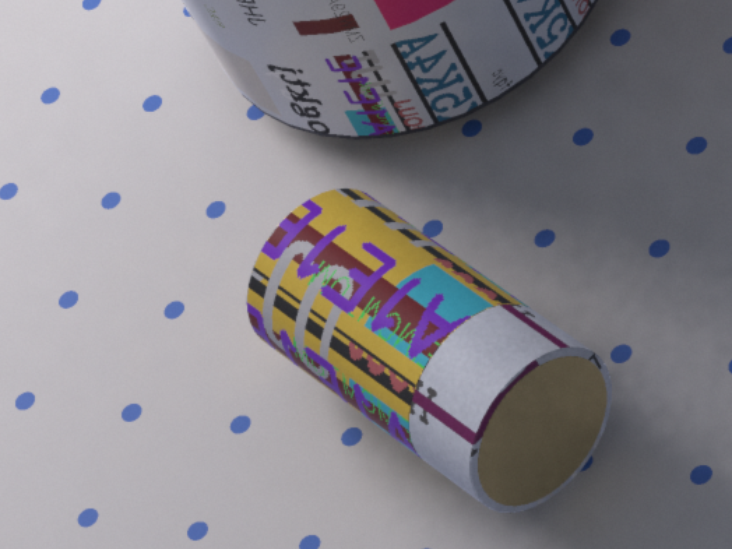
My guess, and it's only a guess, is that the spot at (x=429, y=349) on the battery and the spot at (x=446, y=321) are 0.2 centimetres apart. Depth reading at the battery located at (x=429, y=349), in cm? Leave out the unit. 68.8
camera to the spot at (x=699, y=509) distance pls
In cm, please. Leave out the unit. 68.9
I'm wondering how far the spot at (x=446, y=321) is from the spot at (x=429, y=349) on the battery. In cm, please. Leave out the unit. 0.5
